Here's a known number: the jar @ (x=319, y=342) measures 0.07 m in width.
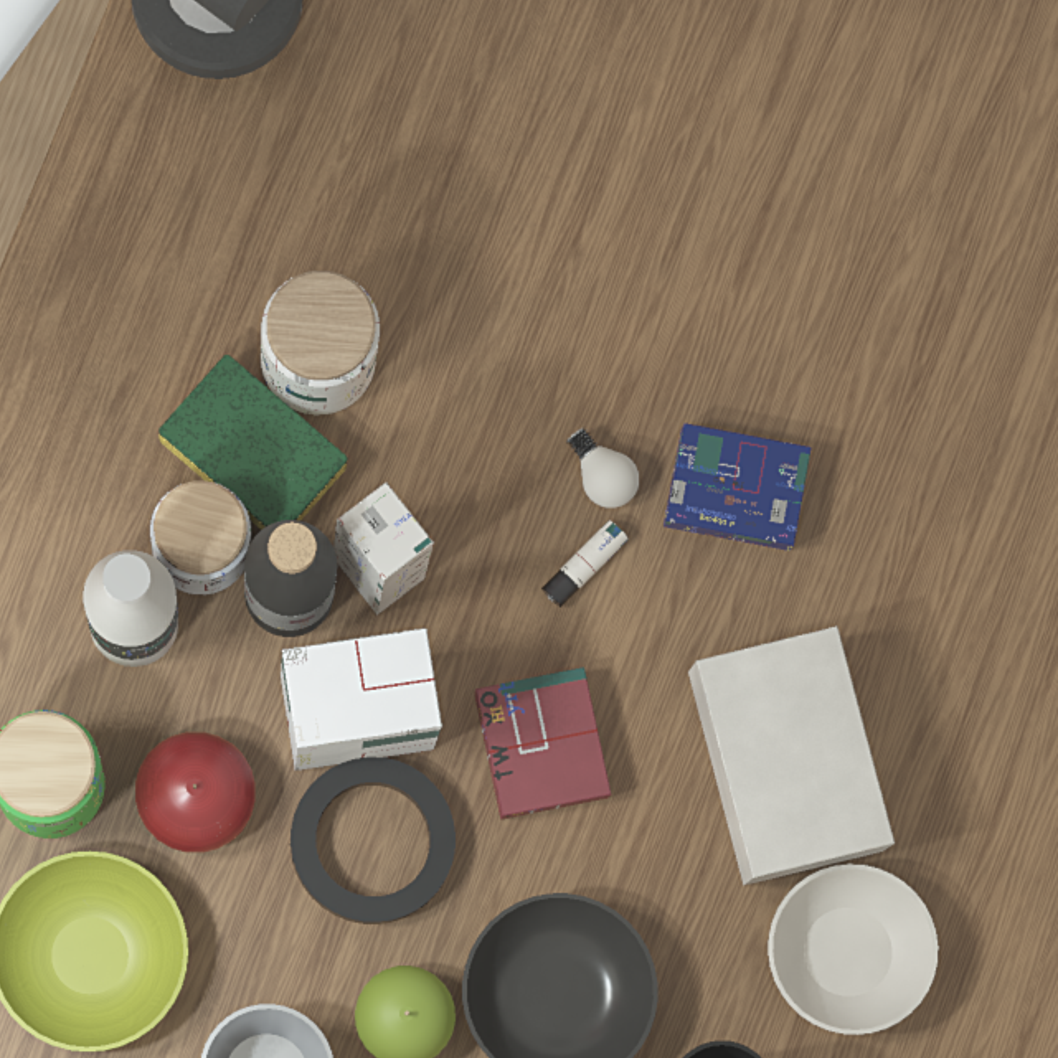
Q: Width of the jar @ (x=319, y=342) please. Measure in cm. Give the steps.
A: True size ~ 7.0 cm (given)
No estimate is needed, so the answer is 7.0 cm.
